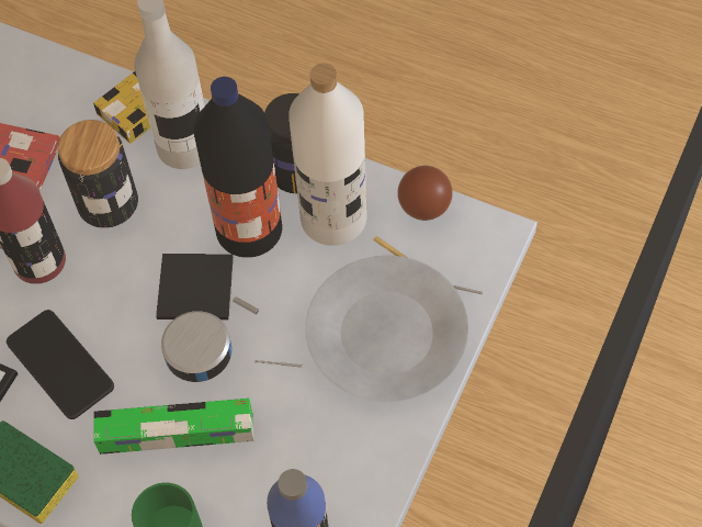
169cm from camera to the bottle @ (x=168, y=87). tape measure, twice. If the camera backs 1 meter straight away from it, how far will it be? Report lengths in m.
2.69

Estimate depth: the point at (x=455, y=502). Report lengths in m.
2.5

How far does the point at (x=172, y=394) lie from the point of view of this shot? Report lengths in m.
1.69

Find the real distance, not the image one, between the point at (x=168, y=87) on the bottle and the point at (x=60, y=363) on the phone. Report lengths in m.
0.37

